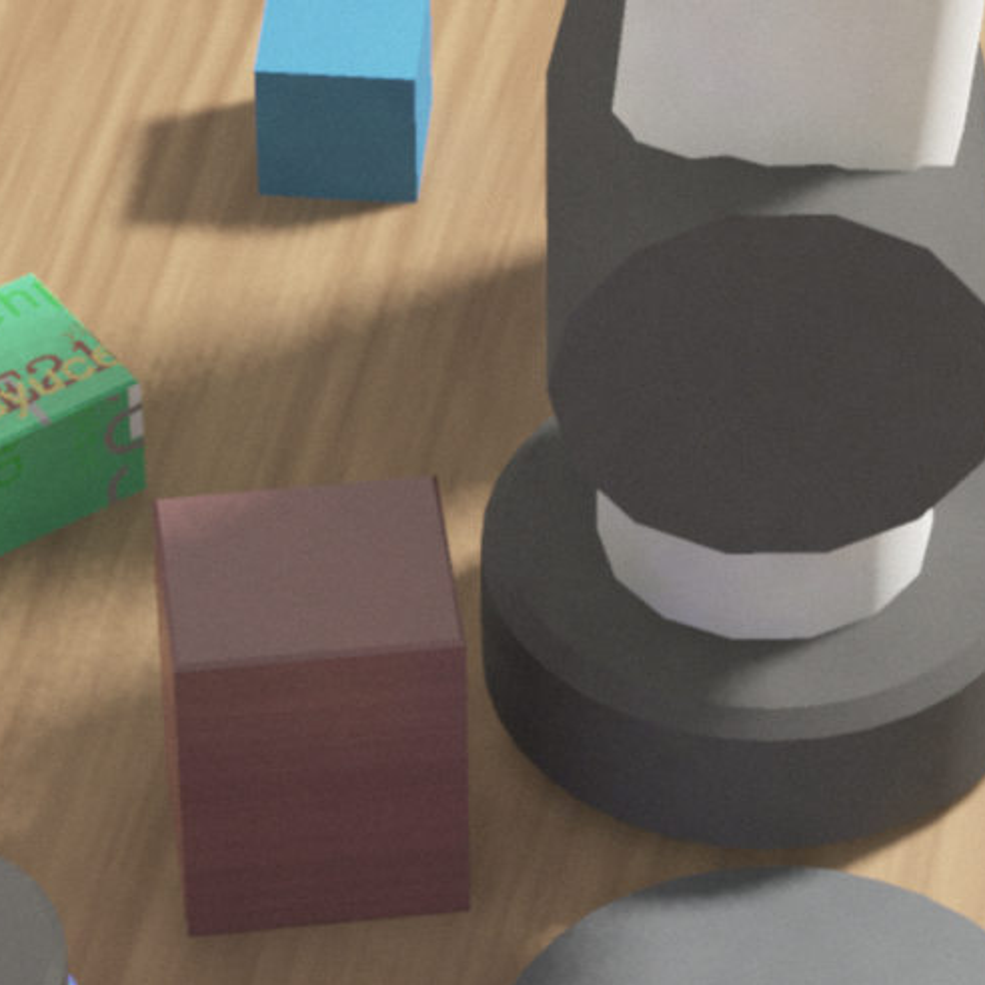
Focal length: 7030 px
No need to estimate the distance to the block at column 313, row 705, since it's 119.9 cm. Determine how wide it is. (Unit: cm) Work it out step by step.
Depth: about 119.9 cm (your figure)
Opposite edges: (164, 719), (465, 693)
Span in the image = sqrt((465 - 164)^2 + (719 - 693)^2) = 302 px
True span = depth * span in the image / focal length = 119.9 * 302 / 7030 = 5.2 cm
